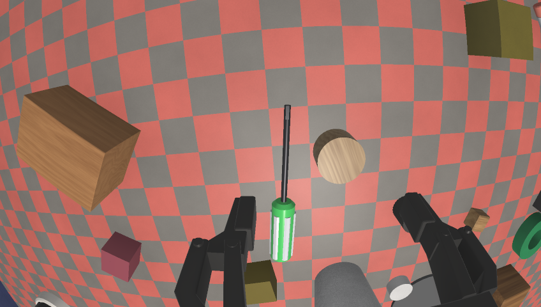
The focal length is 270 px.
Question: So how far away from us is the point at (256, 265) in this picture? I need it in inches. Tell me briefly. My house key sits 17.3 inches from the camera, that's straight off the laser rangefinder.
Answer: Close to 9.5 inches.

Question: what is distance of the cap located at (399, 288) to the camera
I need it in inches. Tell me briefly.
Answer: Around 9.6 inches.

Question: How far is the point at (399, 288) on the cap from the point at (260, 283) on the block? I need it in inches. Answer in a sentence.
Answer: It comes to 5.9 inches.

